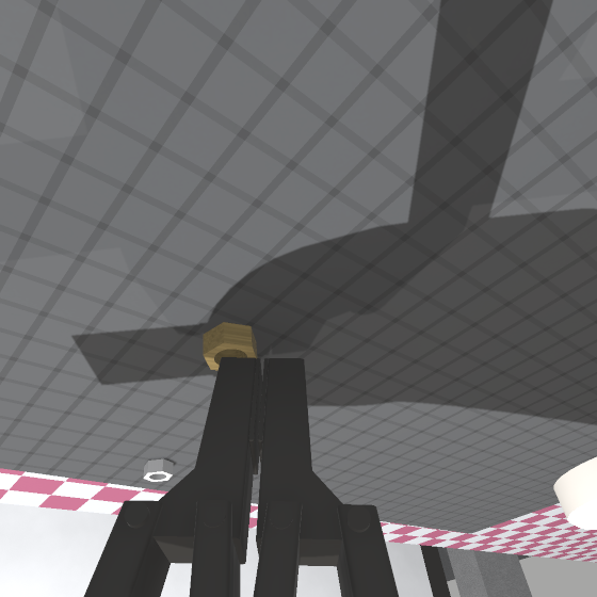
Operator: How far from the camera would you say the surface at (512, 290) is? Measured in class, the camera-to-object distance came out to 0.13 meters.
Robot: 0.13 meters
